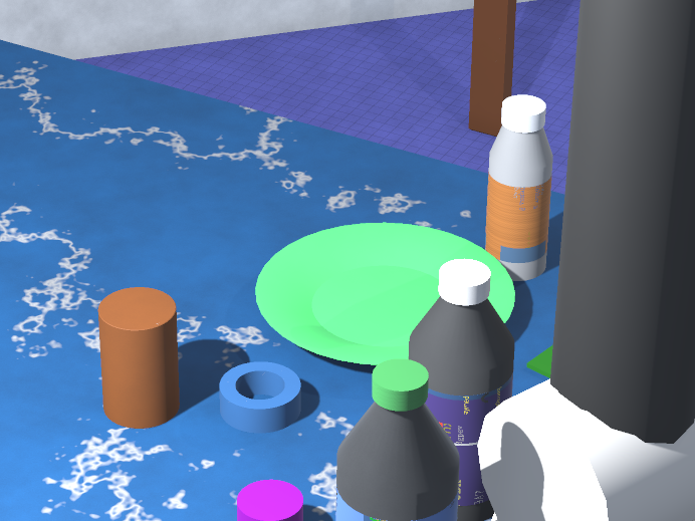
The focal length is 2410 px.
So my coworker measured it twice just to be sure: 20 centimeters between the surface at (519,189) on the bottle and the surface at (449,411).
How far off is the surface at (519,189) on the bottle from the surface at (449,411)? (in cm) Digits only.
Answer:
20
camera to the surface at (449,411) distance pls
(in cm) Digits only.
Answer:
101.9
